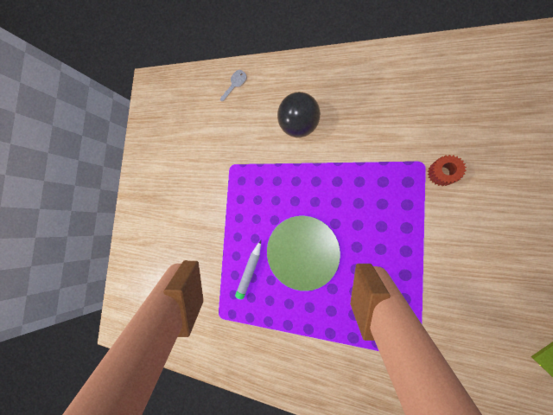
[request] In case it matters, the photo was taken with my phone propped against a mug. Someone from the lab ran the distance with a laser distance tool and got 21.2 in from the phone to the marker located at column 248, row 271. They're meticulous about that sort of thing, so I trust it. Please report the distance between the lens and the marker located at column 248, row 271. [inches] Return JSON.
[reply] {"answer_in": 21.2}
